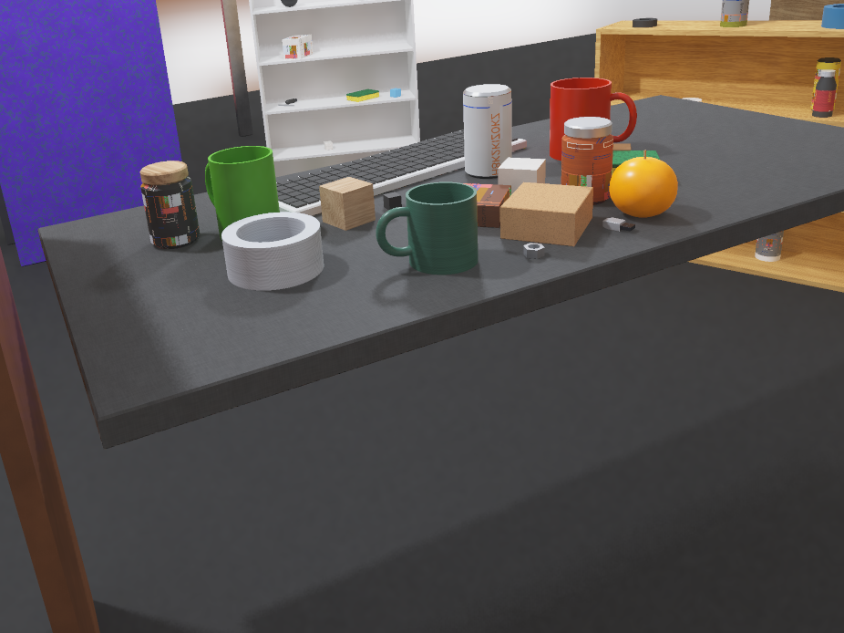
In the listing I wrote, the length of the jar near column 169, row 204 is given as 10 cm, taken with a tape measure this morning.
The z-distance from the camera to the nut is 79 cm.
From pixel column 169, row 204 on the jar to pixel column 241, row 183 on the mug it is 9 cm.
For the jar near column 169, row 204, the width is 6 cm.
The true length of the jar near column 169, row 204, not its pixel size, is 10 cm.
